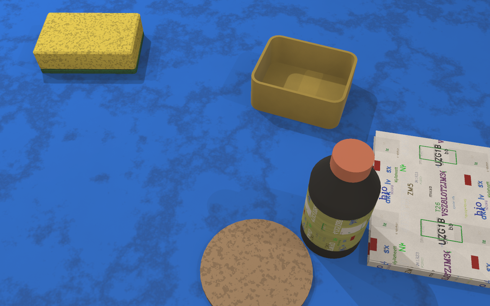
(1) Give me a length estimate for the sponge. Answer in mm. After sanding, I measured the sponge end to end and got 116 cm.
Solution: That 116 cm doesn't fit this picture. I'd estimate 116 millimeters.
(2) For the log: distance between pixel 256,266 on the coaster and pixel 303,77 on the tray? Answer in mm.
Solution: It comes to 236 millimeters.
